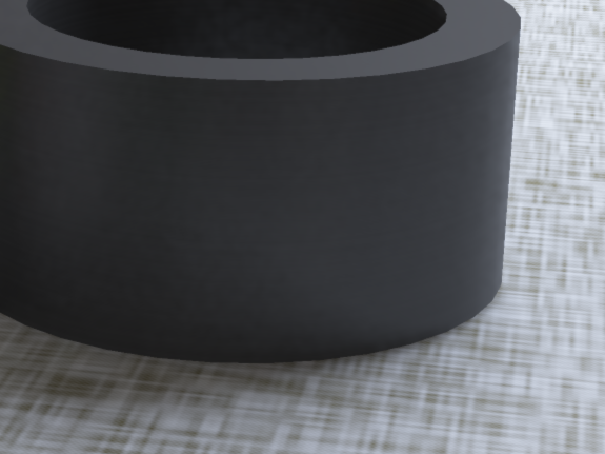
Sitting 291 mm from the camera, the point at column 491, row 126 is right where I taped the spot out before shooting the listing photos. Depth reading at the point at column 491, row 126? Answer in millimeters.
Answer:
The stated value is 291 mm.
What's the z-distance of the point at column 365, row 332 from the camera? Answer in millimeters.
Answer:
Depth: 283 mm.
